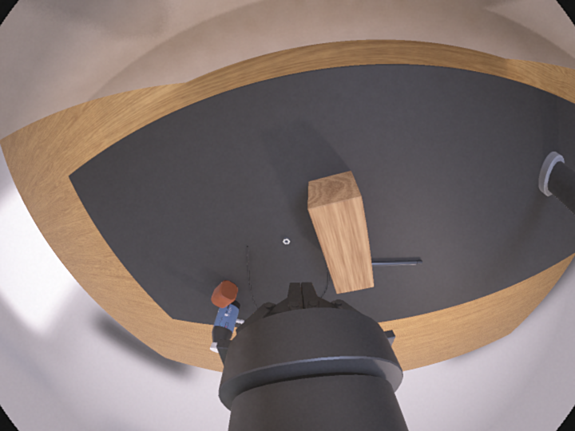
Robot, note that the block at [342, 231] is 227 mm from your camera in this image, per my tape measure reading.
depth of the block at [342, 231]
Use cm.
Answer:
22.7cm
